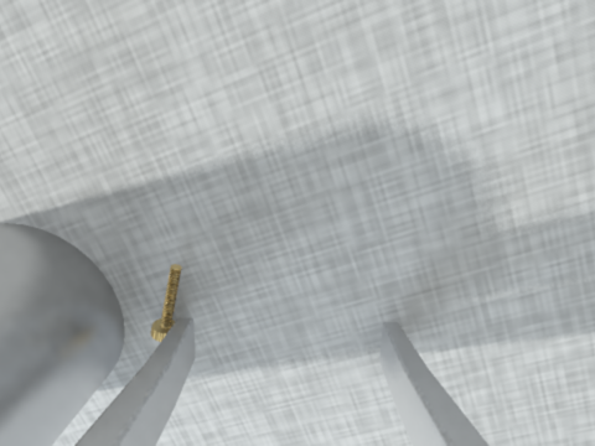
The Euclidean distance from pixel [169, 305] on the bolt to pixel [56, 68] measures 0.086 m.
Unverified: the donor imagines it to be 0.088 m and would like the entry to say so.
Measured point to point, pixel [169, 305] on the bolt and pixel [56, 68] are 0.086 m apart.
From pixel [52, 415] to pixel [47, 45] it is 0.112 m.
